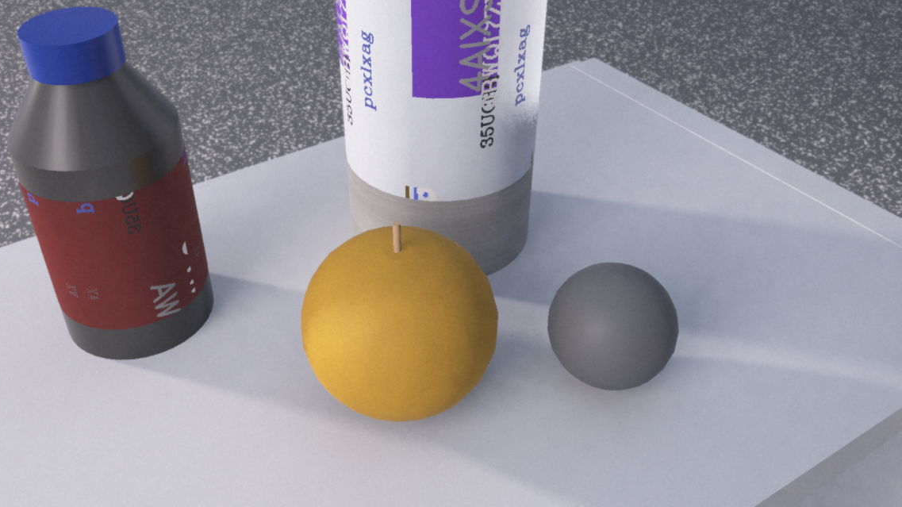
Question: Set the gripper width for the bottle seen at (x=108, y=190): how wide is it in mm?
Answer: Close to 54 mm.

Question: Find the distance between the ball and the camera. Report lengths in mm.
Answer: Estimated at 273 mm.

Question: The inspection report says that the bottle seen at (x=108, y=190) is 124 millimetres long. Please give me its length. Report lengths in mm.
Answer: 124 mm, going by the figure you gave.

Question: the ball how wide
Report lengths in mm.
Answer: 41 mm wide.

